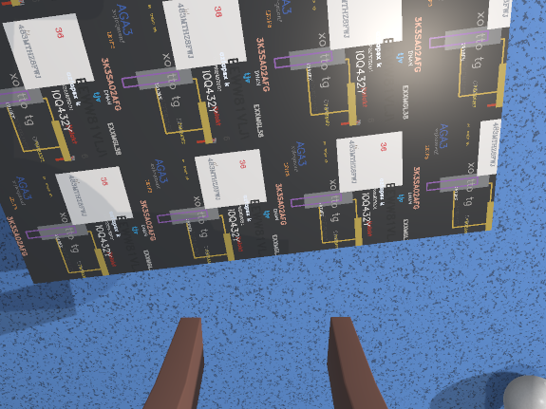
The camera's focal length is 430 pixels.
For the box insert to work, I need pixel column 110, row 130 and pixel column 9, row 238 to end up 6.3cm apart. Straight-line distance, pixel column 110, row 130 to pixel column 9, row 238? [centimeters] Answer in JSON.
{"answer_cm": 9}
